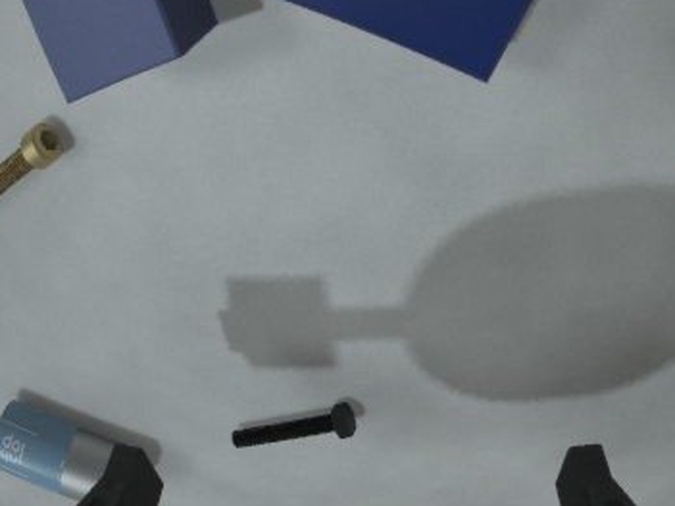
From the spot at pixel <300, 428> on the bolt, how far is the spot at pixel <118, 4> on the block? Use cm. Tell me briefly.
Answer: Looks like 12.6 cm.
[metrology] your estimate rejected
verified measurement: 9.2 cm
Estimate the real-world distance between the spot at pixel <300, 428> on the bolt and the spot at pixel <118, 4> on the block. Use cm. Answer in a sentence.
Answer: It's 9.2 cm, as stated.
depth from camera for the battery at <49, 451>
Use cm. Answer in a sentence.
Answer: That's 11.6 cm.
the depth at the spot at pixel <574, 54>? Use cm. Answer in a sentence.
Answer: The depth is 6.9 cm.
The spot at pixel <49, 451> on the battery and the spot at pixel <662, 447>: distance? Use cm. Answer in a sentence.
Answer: It comes to 16.2 cm.
